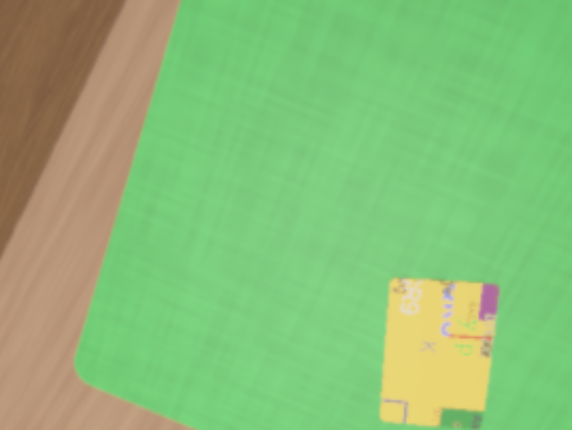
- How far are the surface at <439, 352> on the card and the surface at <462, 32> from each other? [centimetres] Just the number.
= 16.2
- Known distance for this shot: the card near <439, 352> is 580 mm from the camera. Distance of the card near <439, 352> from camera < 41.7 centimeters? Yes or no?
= No.
